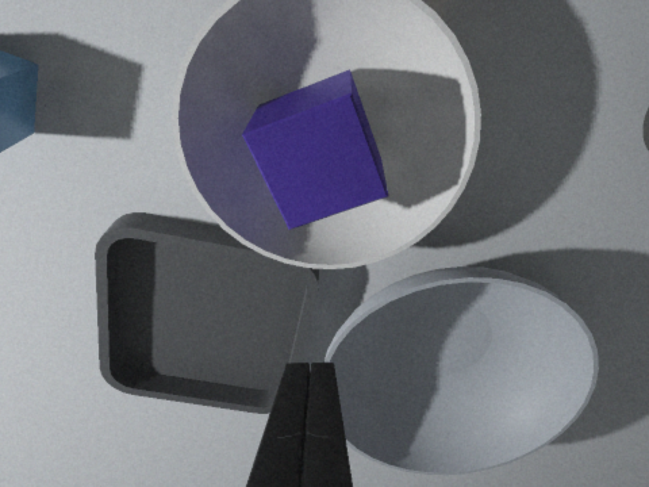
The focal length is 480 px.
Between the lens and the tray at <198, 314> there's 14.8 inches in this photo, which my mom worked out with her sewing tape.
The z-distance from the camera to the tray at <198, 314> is 14.8 inches.
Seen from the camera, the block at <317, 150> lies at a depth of 9.5 inches.
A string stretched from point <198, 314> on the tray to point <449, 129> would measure 9.1 inches.
